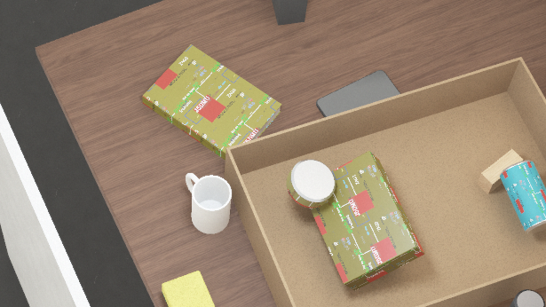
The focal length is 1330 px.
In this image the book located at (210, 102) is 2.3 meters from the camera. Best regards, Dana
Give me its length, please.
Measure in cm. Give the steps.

Distance = 230.0 cm (your figure)
Opposite edges: (165, 71), (259, 136)
Apparent size = √((259 − 165)² + (136 − 71)²) = 114 px
Actual size = distance × apparent size / focal length = 230.0 × 114 / 1330 = 19.7 cm
